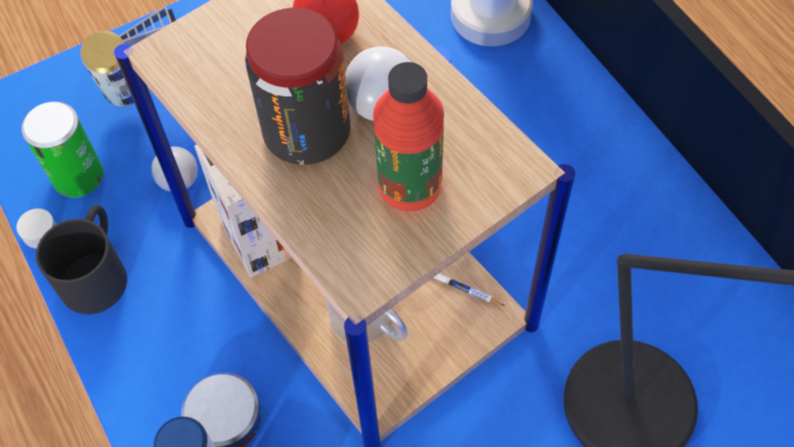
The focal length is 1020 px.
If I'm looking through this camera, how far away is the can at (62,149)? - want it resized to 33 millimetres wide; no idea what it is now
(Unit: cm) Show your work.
Actual span ≈ 6.5 cm
Edges: (38, 162), (88, 137)
Span in the image = √((88 - 38)² + (162 - 137)²) = 56 px
Distance from the camera = focal length · actual span / span in the image = 1020 · 6.5 / 56 = 118.4 cm
